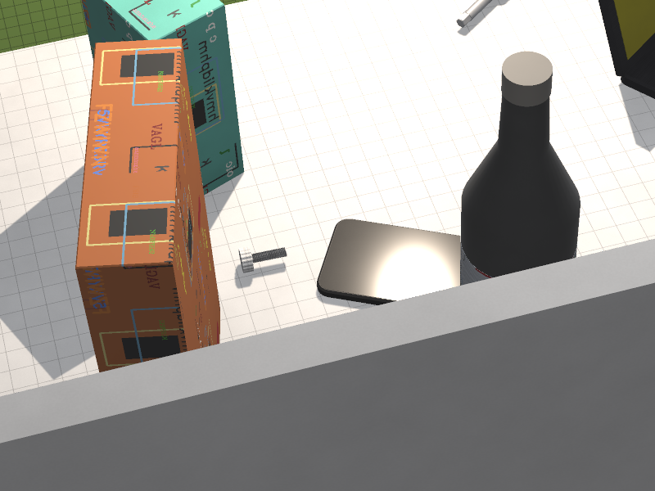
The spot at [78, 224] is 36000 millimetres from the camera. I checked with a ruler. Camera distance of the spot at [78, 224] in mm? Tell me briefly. 36000 millimetres can't be right. It looks like about 1400 millimetres.
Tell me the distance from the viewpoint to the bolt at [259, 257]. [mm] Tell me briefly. That's 1353 millimetres.
